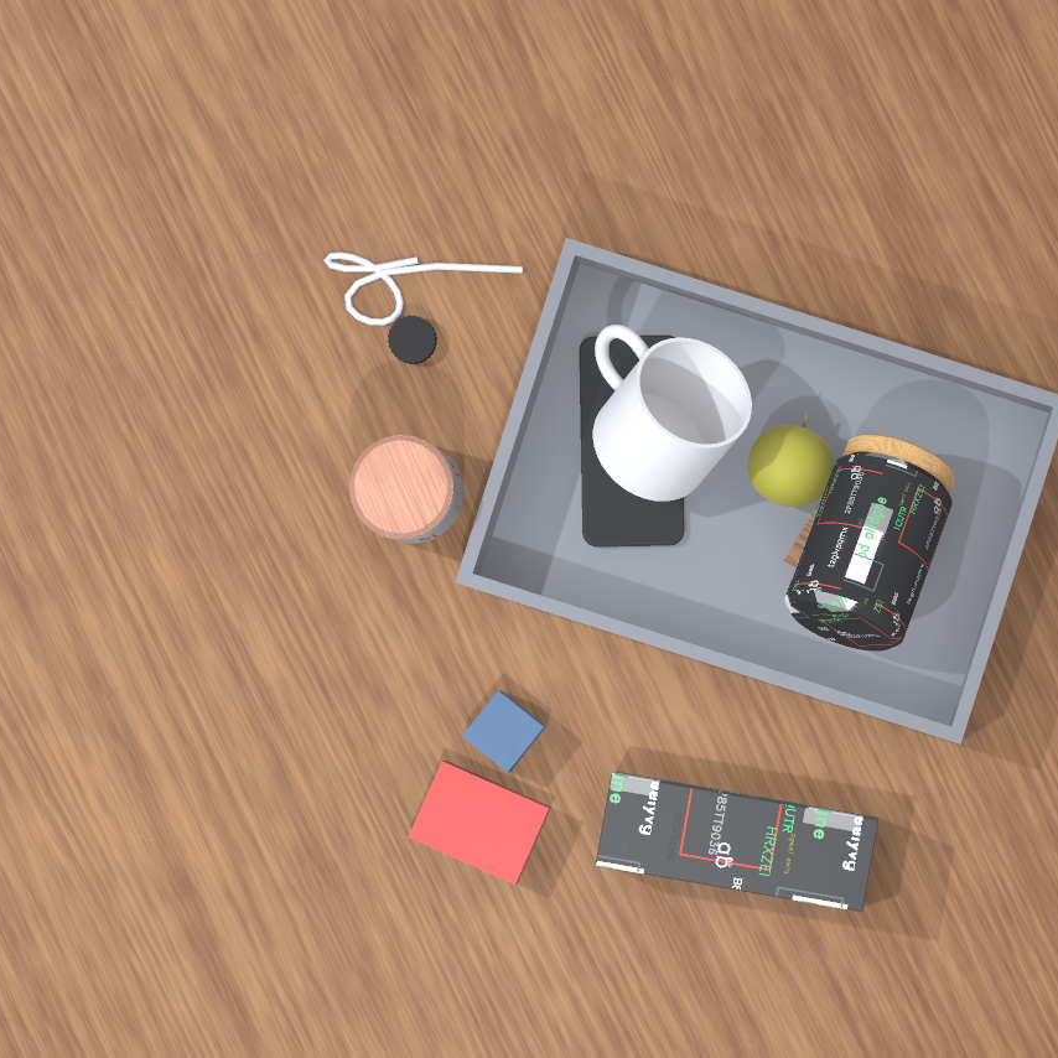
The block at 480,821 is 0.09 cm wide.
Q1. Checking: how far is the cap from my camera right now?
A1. I'd say 3.58m.

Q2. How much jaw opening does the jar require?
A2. Maybe 0.09m.

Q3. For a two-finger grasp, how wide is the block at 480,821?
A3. About 0.09m, going by the photo. Is 0.09 cm a typo?

